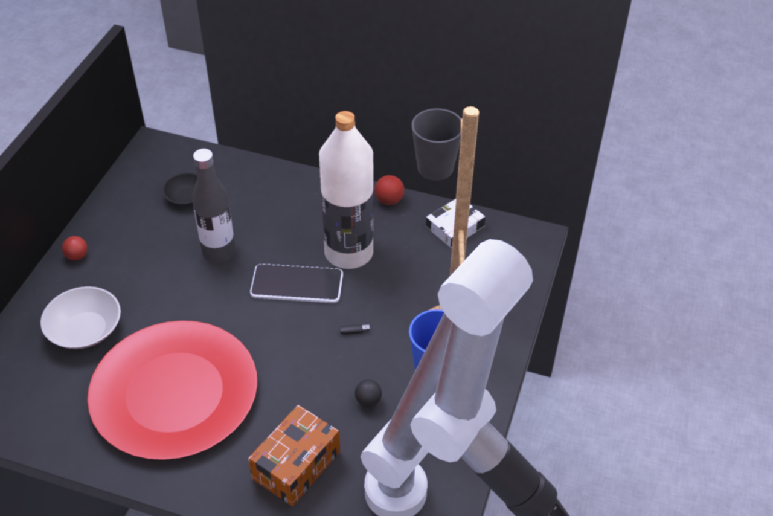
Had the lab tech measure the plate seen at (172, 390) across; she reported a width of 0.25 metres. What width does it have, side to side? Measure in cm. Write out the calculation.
Real size = 25.0 cm (from the question)
So the width is 25.0 cm.
